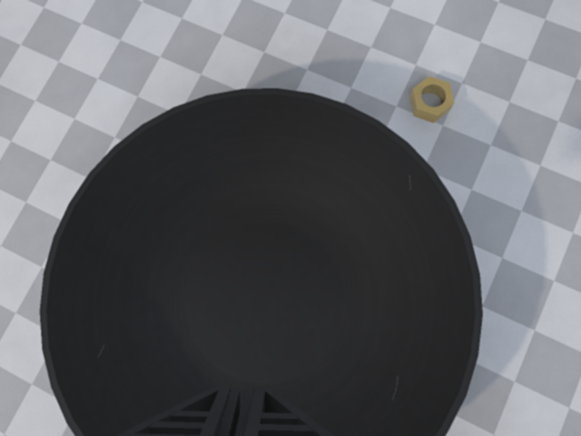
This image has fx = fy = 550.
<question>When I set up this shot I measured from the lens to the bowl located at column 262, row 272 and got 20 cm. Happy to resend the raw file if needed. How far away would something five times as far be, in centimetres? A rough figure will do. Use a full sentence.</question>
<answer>Going by the figure you gave, it's 100 cm.</answer>
